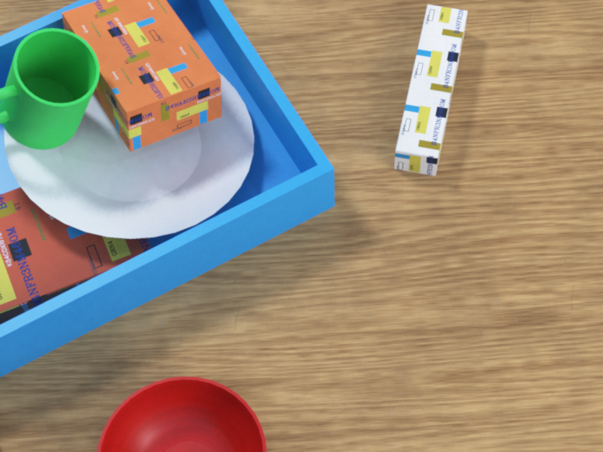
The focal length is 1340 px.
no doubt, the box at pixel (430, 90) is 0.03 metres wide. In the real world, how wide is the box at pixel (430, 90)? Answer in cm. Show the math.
True span ≈ 3.0 cm, as given
So the width is 3.0 cm.
